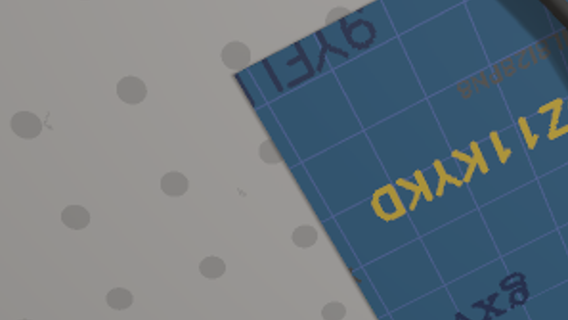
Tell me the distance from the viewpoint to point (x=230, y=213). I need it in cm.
Roughly 23.1 centimeters

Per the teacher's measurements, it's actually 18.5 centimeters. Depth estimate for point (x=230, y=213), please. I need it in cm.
18.5 centimeters

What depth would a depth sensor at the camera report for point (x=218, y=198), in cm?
Roughly 18.3 centimeters

